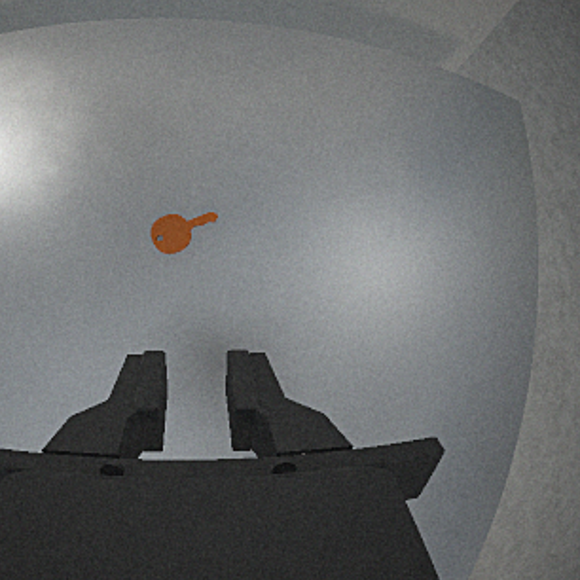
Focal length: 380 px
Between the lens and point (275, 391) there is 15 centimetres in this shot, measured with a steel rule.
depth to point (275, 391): 15 centimetres.
